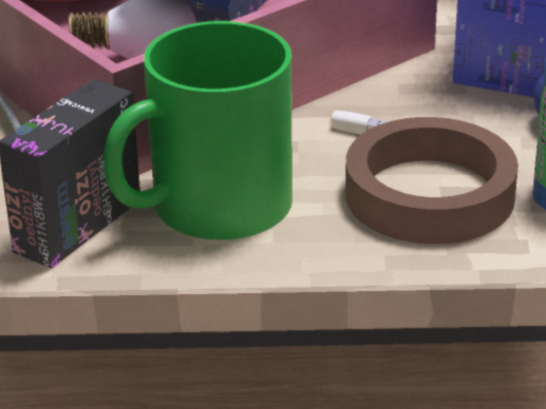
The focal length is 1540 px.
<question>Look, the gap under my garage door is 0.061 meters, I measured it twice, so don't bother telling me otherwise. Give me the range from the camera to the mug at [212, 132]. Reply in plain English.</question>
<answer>The camera is separated from the mug at [212, 132] by 0.838 meters.</answer>
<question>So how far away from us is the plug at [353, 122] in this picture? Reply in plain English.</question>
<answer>The depth of the plug at [353, 122] is 0.965 meters.</answer>
